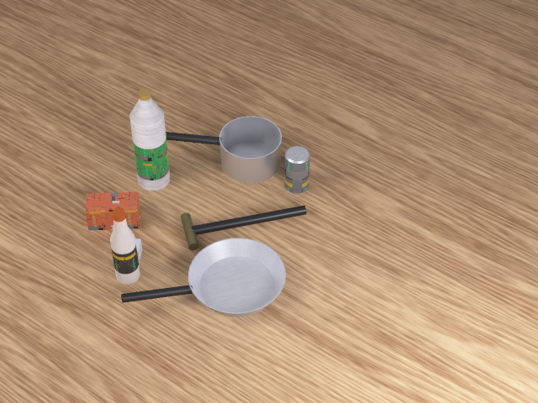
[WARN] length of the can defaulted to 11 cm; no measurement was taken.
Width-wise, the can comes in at 6 cm.
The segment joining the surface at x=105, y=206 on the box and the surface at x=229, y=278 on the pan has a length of 38 cm.
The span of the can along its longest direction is 13 cm.
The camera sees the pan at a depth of 255 cm.
